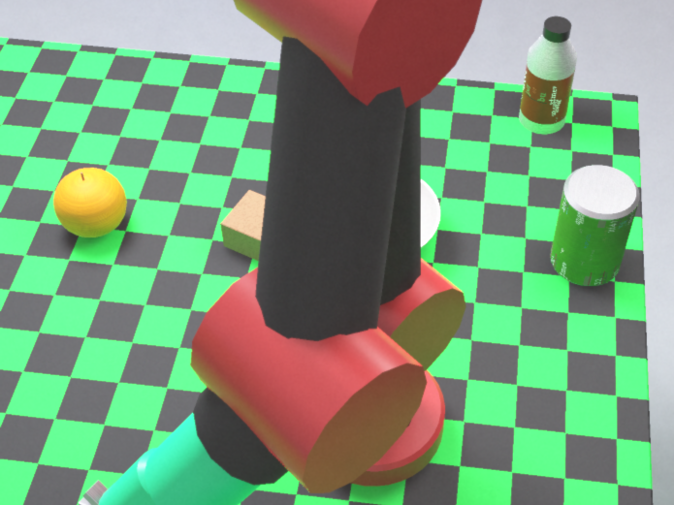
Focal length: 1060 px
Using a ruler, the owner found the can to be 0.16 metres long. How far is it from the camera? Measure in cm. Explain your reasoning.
Physical span = 16.0 cm (your figure)
Endpoints: (578, 284), (608, 166)
Apparent span = sqrt((608 - 578)**2 + (284 - 166)**2) = 122 px
Depth = focal length * physical span / apparent span = 1060 * 16.0 / 122 = 139.0 cm
